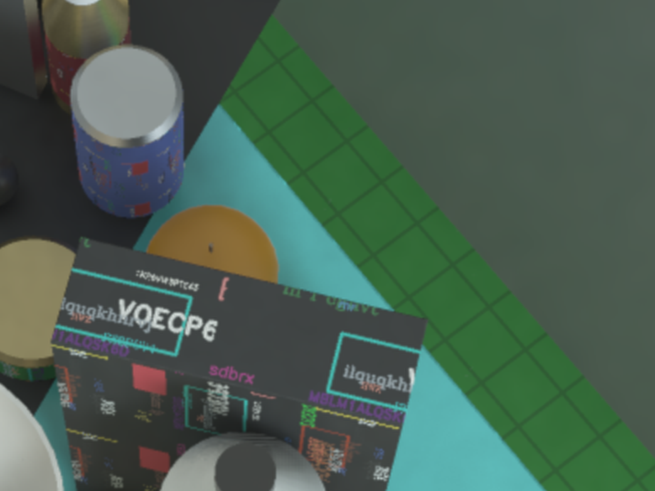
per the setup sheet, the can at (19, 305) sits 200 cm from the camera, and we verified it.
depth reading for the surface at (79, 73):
195 cm
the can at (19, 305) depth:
200 cm
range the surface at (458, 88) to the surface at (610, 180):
28 cm
